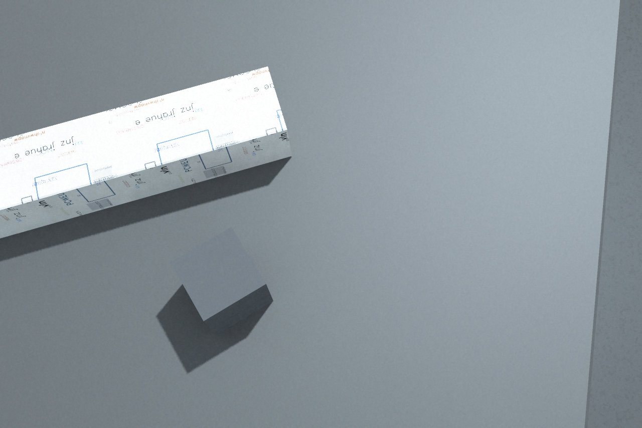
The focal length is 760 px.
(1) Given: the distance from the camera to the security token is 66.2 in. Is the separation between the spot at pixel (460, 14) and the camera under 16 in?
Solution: no
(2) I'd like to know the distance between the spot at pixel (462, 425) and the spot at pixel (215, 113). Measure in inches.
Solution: ~8.4 in
